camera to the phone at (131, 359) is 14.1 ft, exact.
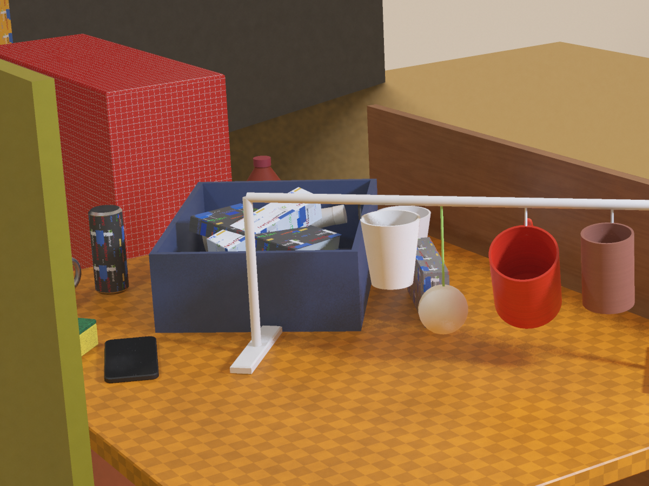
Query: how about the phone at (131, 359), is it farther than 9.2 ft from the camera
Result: yep
